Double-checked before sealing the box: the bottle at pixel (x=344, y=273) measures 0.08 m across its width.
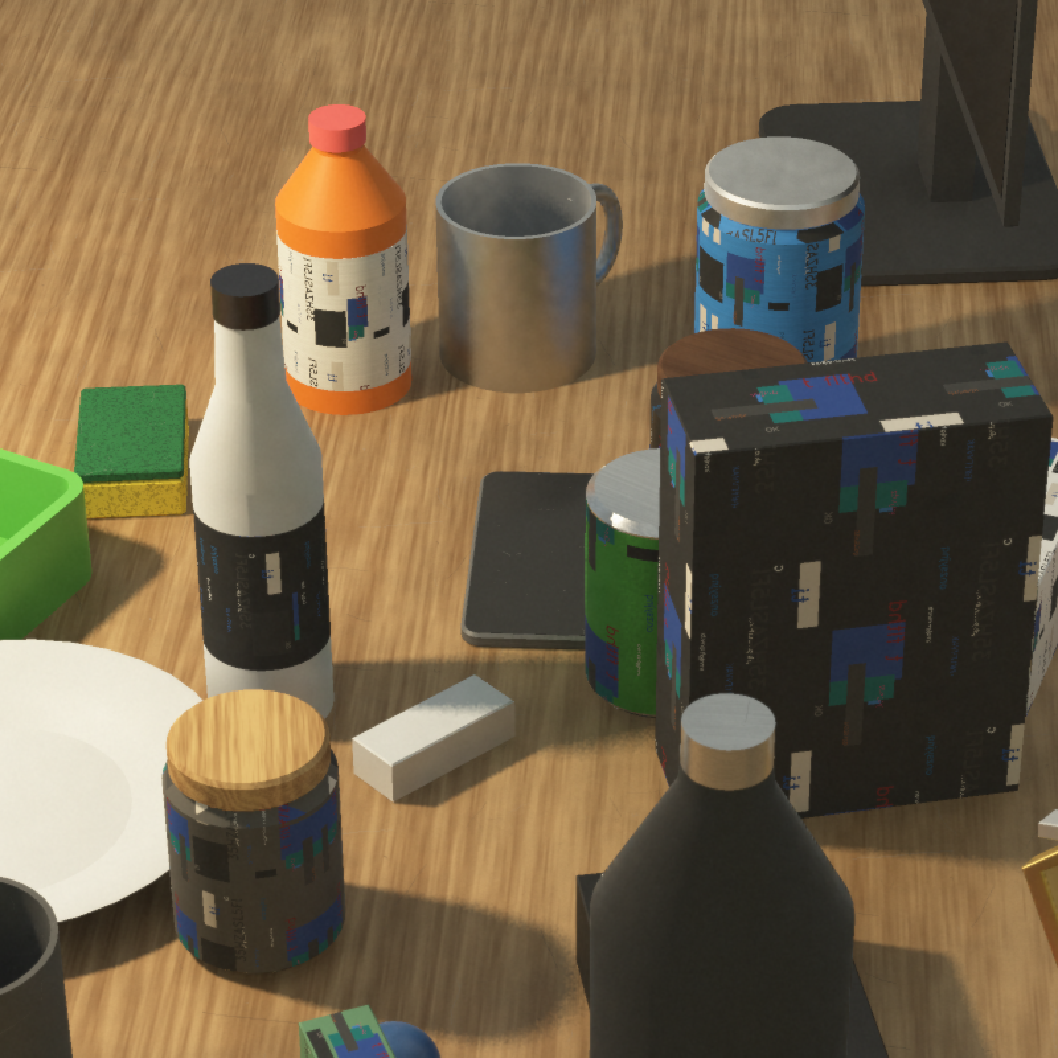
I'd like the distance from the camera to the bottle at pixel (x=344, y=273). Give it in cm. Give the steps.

Real size = 8.0 cm (as stated)
Edges: (278, 263), (407, 256)
Size in pixels = √((407 - 278)² + (263 - 256)²) = 129 px
Focal length ≈ 3320 px
Distance from the camera = focal length · real size / size in pixels = 3320 · 8.0 / 129 = 205.9 cm
